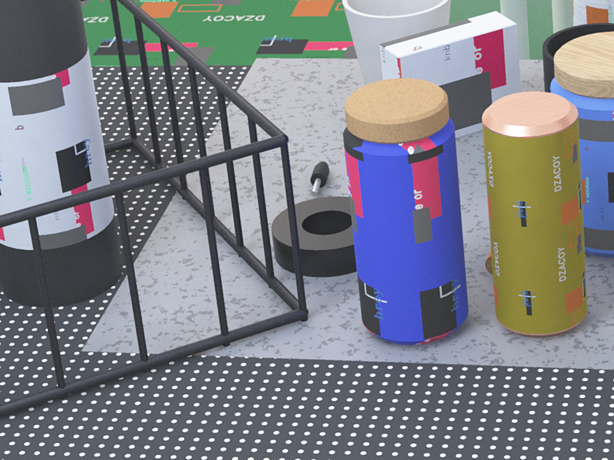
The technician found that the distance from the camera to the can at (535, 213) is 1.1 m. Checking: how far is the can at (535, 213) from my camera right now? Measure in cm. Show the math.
Depth = 110.0 cm (as stated)
Answer: 110.0 cm
